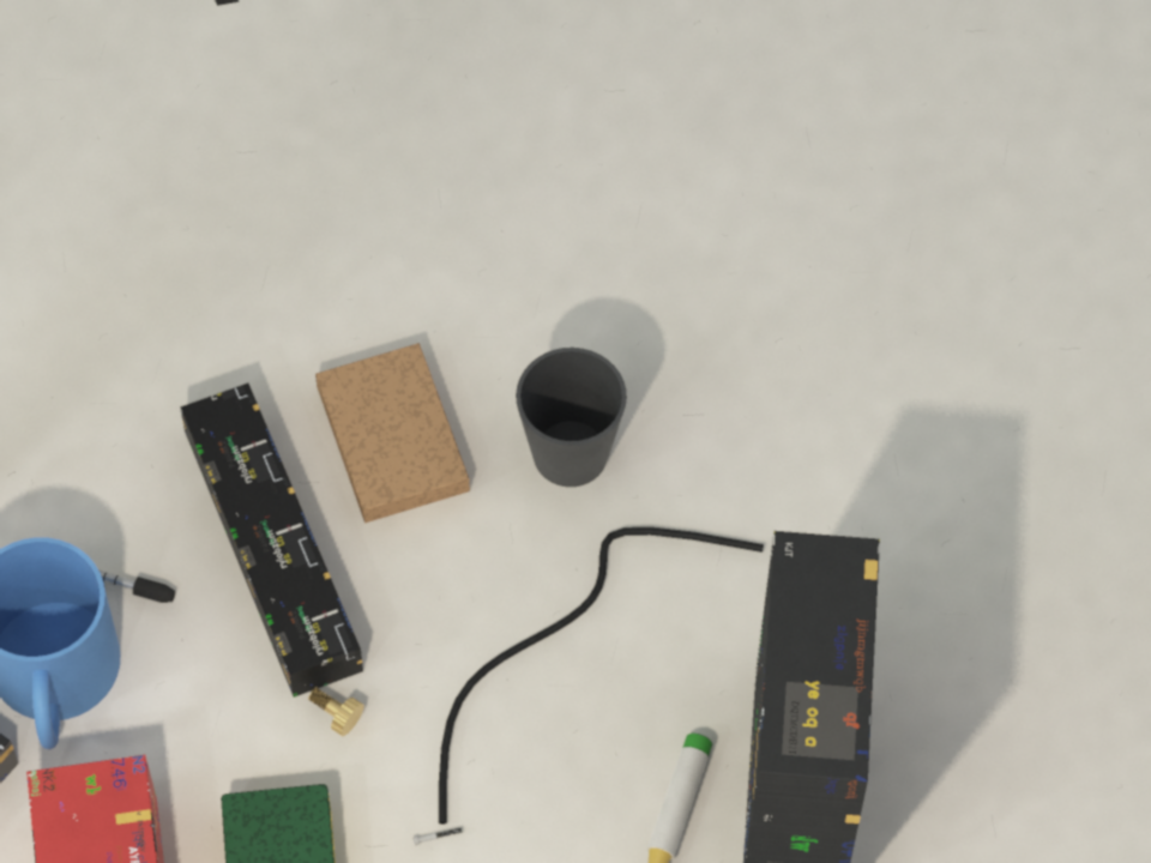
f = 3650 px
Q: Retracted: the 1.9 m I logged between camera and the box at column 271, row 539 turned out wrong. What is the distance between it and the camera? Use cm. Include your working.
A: Physical span ≈ 20.7 cm
Endpoints: (213, 395), (331, 683)
Span in pixels = sqrt((331 - 213)^2 + (683 - 395)^2) = 311 px
Depth = focal length * physical span / span in pixels = 3650 * 20.7 / 311 = 242.9 cm
